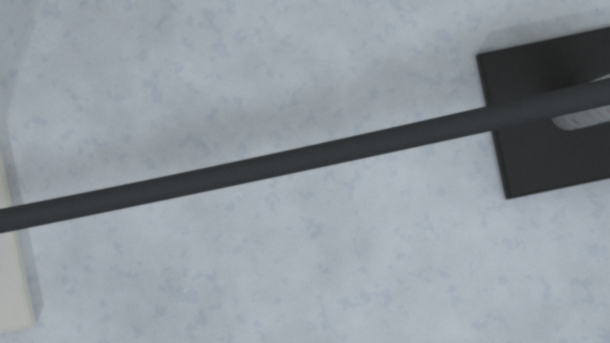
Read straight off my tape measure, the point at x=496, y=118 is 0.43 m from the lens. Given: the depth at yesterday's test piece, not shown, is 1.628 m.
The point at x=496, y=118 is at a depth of 0.43 m.
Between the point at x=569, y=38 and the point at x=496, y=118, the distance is 0.164 m.
